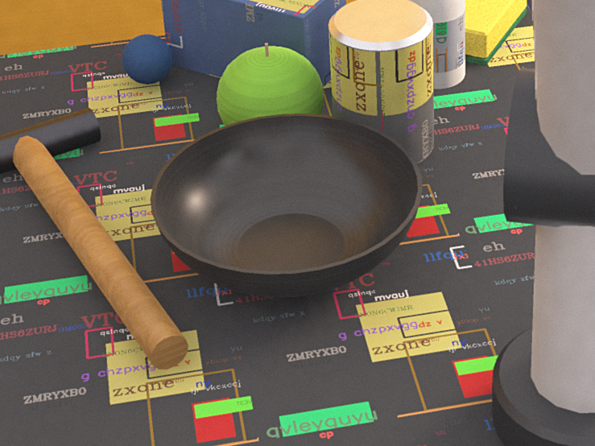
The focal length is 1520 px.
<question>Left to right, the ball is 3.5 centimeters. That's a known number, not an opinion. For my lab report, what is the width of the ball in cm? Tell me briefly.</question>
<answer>According to the information above, 3.5 centimeters.</answer>
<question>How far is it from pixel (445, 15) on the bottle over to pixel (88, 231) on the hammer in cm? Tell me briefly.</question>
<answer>I get 29.5 centimeters.</answer>
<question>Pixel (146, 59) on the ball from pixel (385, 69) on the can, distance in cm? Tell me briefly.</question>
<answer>21.1 centimeters</answer>
